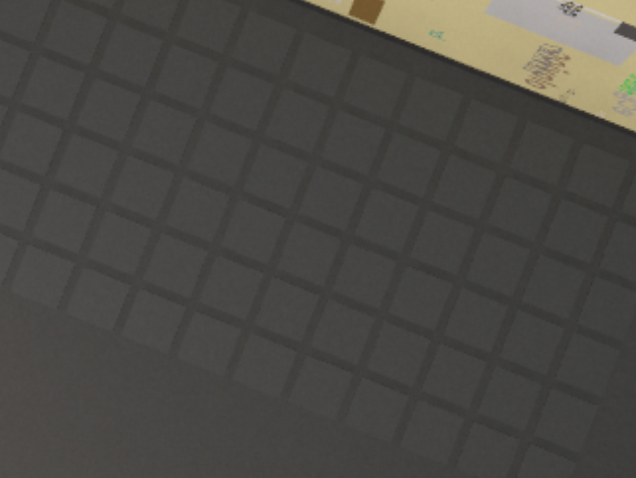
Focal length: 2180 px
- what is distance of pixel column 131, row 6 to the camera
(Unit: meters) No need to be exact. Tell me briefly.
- It's roughly 0.69 meters from the lens.
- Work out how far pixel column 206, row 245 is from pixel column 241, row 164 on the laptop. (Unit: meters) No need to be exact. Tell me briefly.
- It's about 0.03 meters.
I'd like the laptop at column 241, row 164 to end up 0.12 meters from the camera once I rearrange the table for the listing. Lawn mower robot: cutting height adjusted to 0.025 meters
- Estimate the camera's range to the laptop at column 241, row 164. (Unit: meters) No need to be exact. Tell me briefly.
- Close to 0.69 meters.
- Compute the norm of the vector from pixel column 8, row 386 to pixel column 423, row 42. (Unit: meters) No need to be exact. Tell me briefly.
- Straight line: 0.17 meters.
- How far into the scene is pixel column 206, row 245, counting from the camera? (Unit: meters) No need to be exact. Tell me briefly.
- Its depth is about 0.69 meters.
